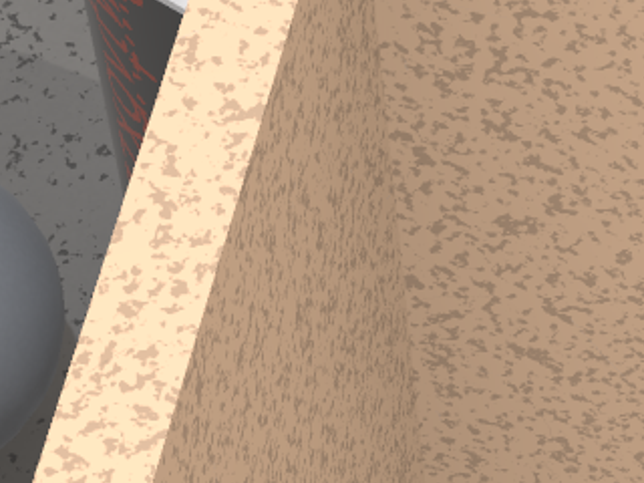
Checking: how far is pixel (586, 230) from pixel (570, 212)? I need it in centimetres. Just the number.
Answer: 0.3
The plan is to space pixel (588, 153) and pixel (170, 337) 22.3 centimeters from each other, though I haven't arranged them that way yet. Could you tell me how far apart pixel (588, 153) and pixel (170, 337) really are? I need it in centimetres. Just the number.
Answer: 6.6
